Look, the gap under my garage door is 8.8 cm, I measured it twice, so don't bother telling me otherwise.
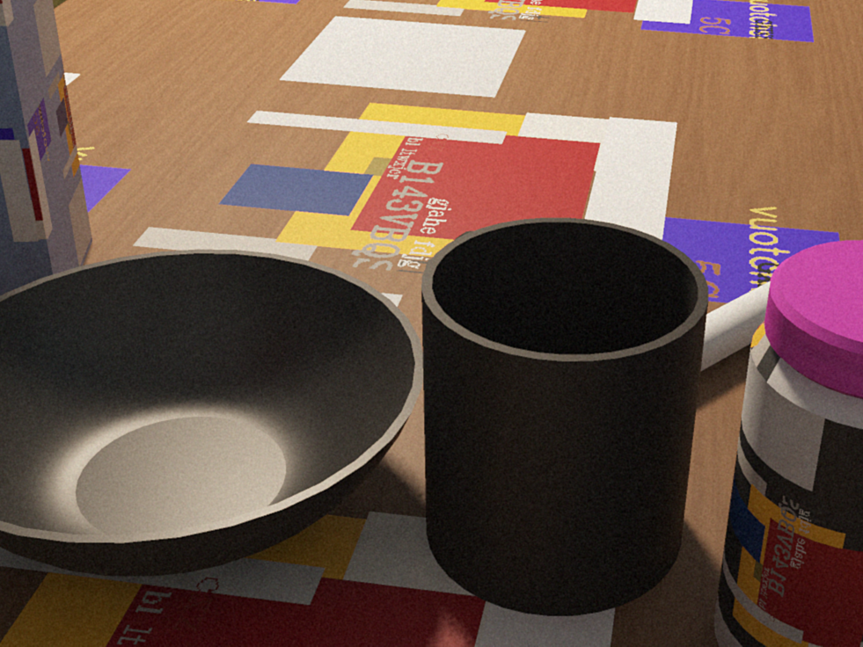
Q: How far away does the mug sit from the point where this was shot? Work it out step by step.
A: Physical size ≈ 7.8 cm
Opposite edges: (424, 416), (695, 416)
Size in pixels = 695 − 424 = 271 px
Focal length ≈ 1280 px
Distance = focal length × physical size ÷ size in pixels = 1280 × 7.8 ÷ 271 = 36.8 cm
